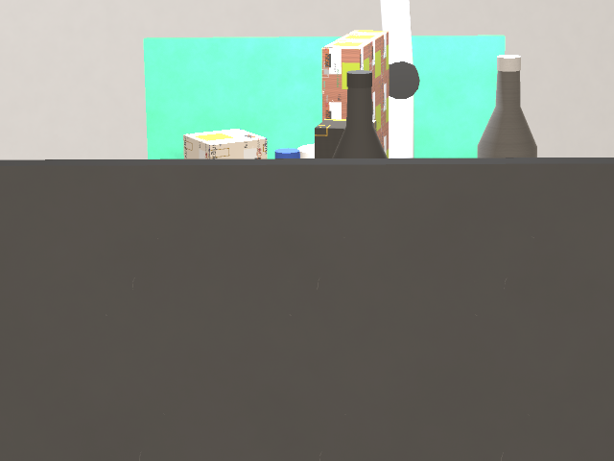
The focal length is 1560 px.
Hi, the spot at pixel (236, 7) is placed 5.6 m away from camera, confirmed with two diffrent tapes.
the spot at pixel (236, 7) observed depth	5.6 m
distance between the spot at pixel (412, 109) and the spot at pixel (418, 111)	0.3 m
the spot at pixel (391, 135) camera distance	2.5 m
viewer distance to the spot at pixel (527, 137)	2 m
